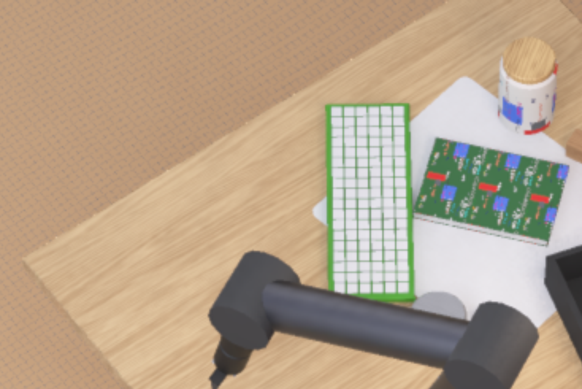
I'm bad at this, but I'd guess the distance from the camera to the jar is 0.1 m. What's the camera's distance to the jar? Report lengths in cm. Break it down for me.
Actual size ~ 8.4 cm
Edge pixels: (500, 84), (556, 87)
Size in pixels = sqrt((556 - 500)**2 + (87 - 84)**2) = 56 px
Focal length ~ 3620 px
Depth = focal length * actual size / size in pixels = 3620 * 8.4 / 56 = 543.0 cm
